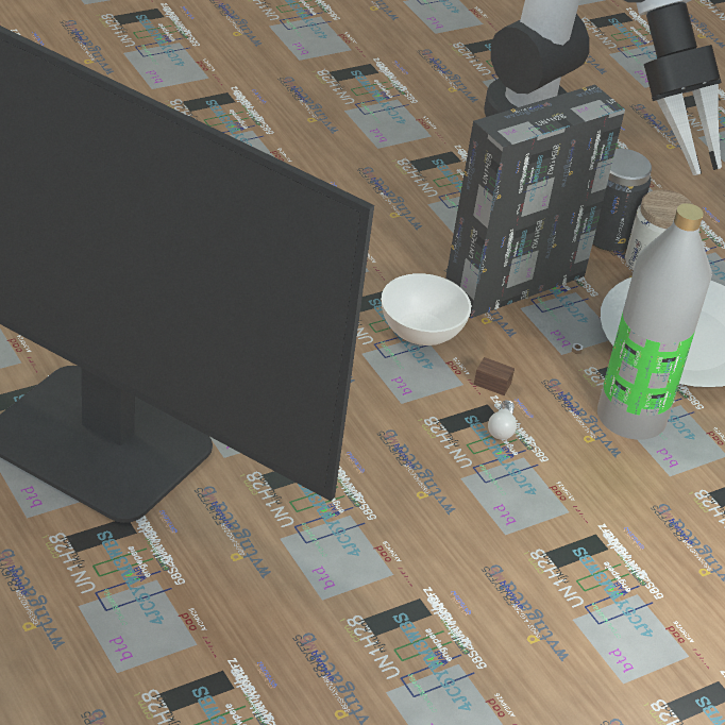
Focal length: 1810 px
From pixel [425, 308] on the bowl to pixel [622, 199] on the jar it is 0.31 m.
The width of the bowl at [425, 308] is 0.11 m.
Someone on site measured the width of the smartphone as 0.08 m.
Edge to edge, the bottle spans 0.09 m.
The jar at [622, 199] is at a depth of 2.4 m.
